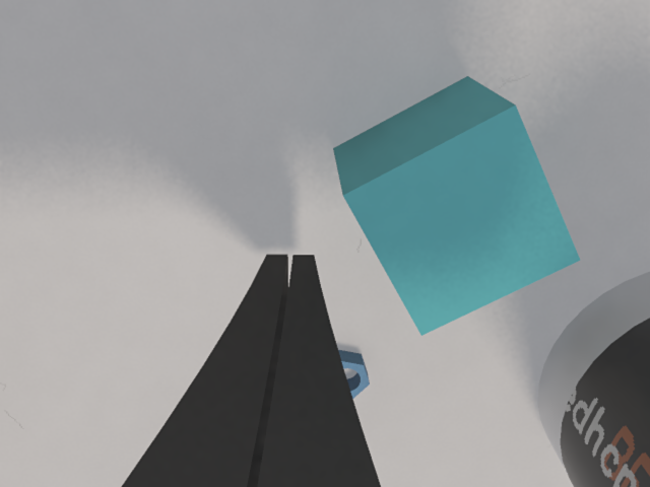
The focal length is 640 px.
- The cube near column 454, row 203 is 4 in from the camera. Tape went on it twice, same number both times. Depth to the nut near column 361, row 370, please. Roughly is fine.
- 6 in
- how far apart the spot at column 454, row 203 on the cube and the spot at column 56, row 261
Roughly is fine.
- 3 in
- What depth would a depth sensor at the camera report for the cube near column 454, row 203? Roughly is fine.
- 4 in
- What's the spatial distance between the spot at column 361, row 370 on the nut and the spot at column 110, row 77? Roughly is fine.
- 3 in
